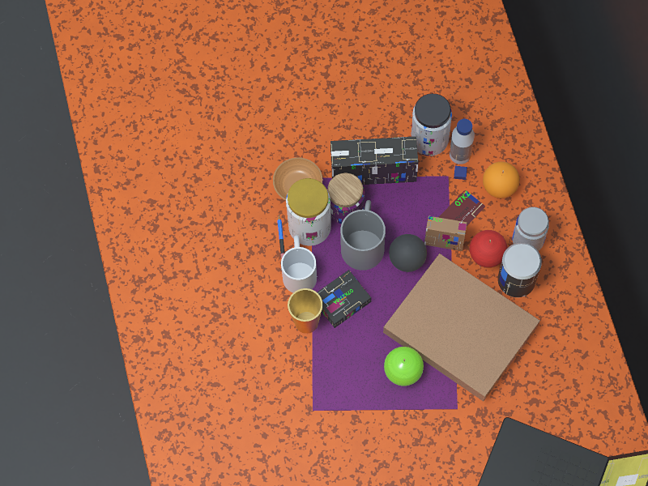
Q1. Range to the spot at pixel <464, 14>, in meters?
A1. 3.25

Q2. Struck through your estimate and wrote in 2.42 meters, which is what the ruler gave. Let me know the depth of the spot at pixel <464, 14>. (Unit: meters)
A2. 2.42

